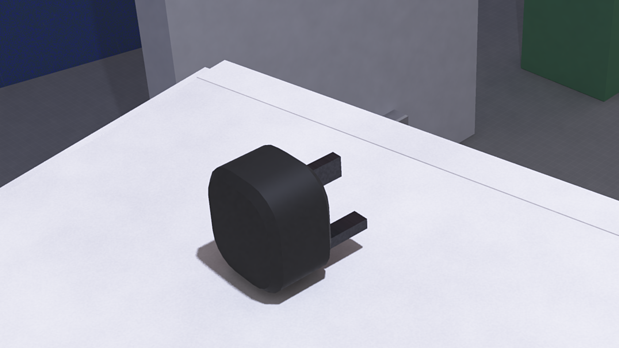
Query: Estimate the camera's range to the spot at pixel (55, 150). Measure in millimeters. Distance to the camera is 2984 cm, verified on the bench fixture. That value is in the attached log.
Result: Roughly 2984 millimeters. The 2984 cm figure must have the wrong number or unit.
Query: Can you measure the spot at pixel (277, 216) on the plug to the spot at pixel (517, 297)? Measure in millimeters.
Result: 82 millimeters
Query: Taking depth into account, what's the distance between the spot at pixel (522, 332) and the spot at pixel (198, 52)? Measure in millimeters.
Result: 1871 millimeters
